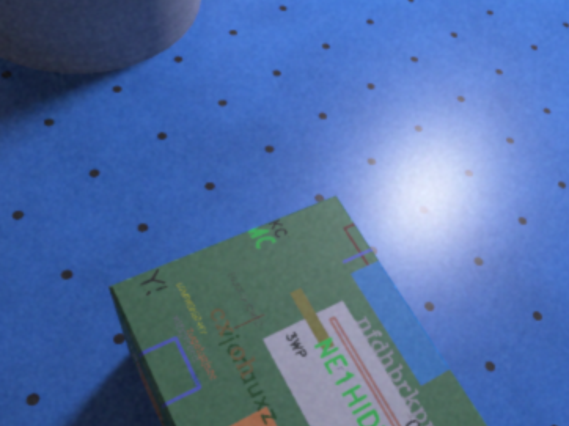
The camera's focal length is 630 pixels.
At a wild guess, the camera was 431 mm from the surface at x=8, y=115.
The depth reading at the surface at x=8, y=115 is 219 mm.
